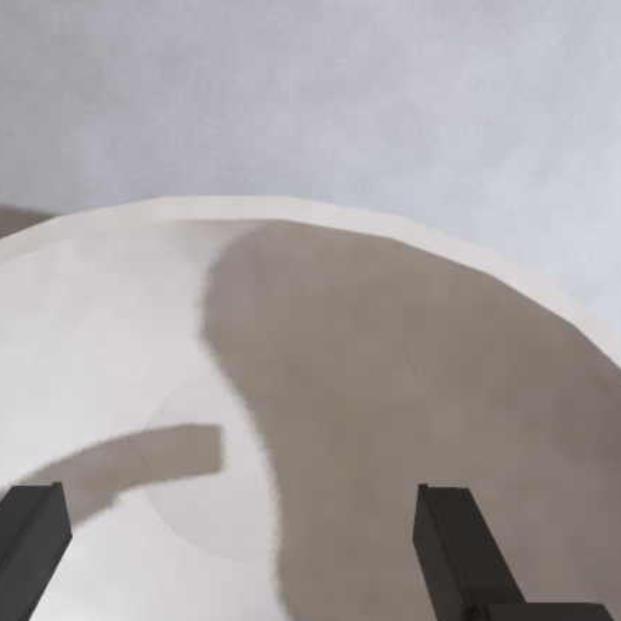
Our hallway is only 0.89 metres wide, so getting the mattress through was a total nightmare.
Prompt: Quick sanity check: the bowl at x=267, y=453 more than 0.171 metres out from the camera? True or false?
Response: false

